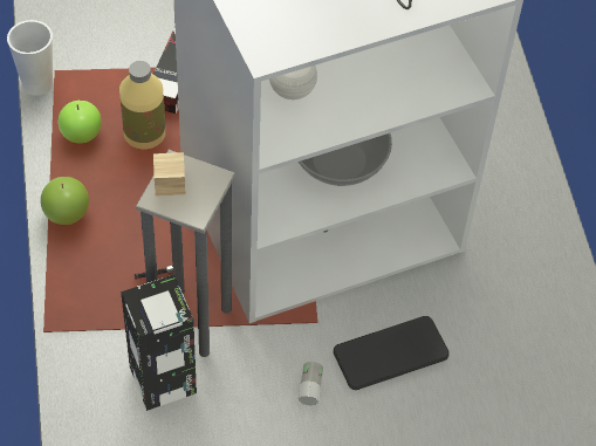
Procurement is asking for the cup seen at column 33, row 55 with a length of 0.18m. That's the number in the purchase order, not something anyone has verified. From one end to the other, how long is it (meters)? 0.11
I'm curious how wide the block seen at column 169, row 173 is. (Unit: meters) 0.03
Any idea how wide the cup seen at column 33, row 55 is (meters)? 0.06
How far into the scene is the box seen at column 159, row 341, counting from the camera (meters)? 1.74
